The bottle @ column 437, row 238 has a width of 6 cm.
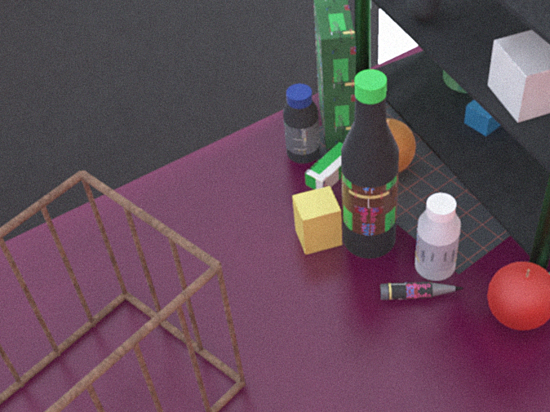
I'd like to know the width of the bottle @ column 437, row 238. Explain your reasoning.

Actual size = 6.0 cm (given)
No estimate is needed, so the answer is 6.0 cm.
